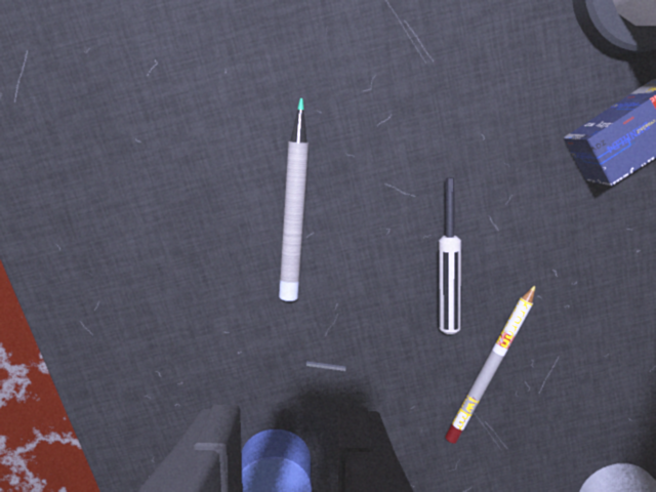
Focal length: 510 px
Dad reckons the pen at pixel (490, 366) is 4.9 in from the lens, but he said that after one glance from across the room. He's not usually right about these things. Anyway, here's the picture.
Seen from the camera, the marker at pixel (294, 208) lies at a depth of 14.8 in.
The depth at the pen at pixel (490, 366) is 16.5 in.
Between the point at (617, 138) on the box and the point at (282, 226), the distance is 9.6 in.
